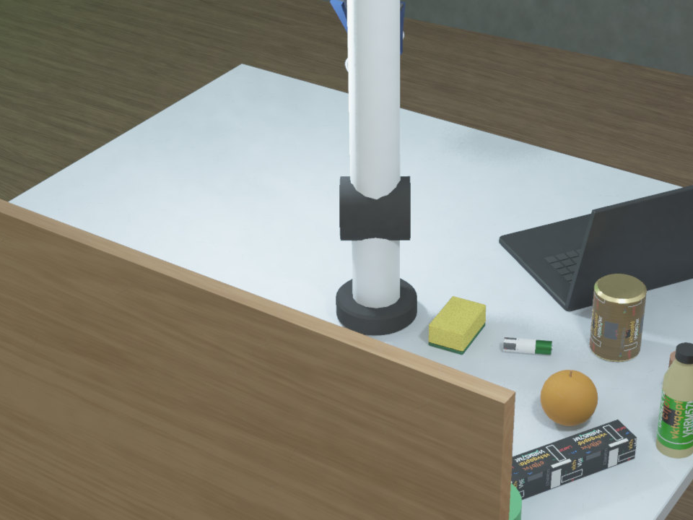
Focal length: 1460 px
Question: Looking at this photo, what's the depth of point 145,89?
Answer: roughly 4.92 meters

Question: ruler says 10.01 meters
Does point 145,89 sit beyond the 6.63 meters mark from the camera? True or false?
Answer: true

